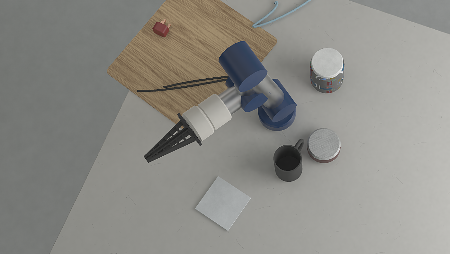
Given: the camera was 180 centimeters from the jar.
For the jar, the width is 7 centimeters.
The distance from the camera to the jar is 180 centimeters.
